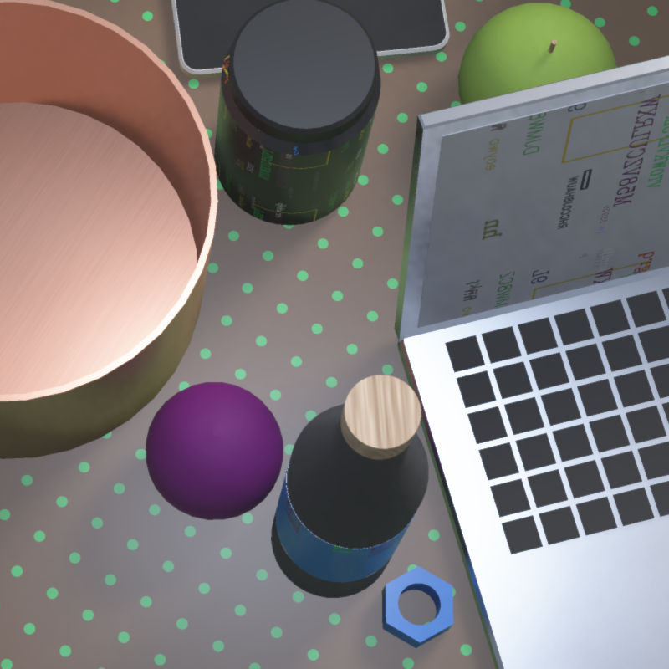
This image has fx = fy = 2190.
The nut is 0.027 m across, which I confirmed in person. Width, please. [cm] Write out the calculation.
Actual span = 2.7 cm, as given
Answer: 2.7 cm
